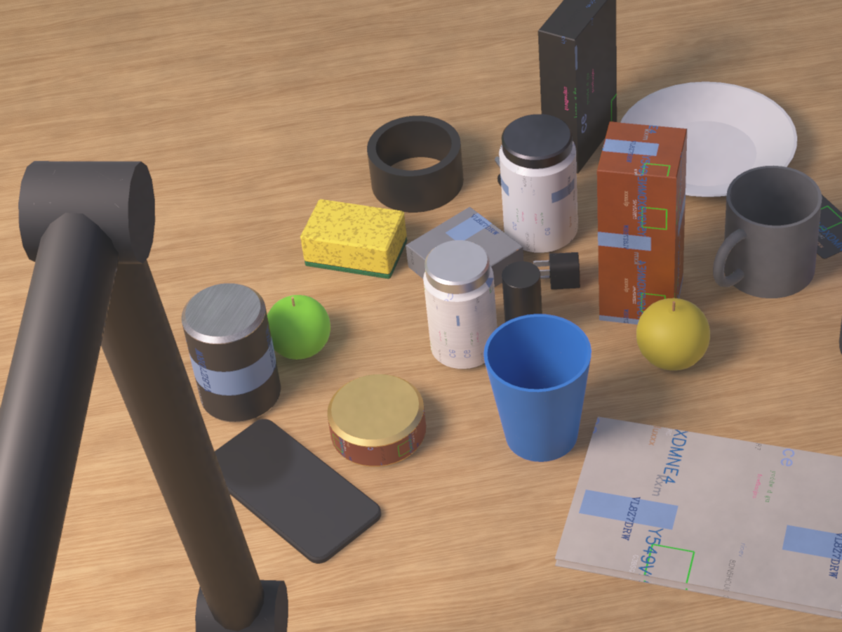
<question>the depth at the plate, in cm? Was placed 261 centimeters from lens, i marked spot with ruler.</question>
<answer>261</answer>
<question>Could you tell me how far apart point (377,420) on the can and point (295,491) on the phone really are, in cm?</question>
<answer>13</answer>
